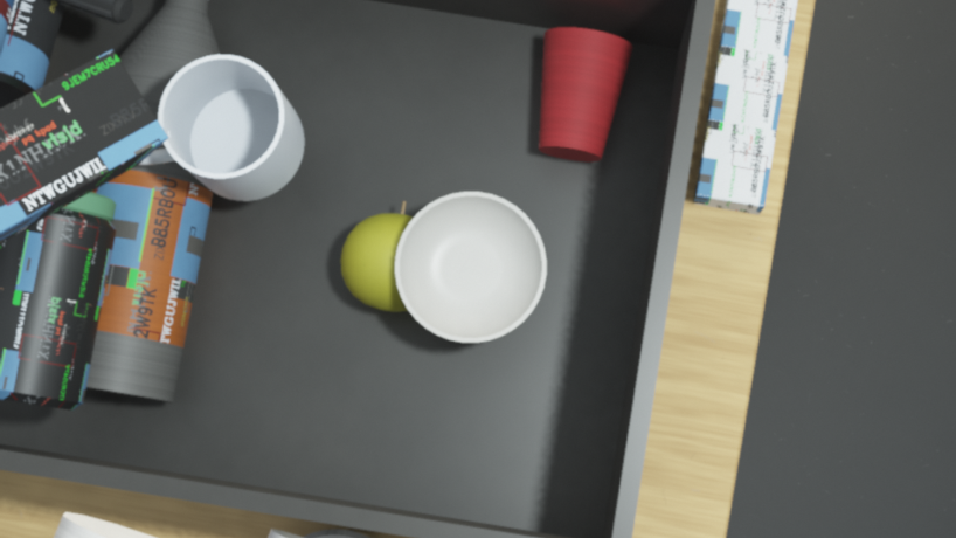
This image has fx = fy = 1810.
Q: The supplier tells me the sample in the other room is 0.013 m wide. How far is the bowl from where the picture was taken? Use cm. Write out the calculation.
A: Actual size ≈ 10.5 cm
Opposite edges: (395, 267), (545, 267)
Apparent size = 545 - 395 = 150 px
Depth = focal length × actual size / apparent size = 1810 × 10.5 / 150 = 126.7 cm
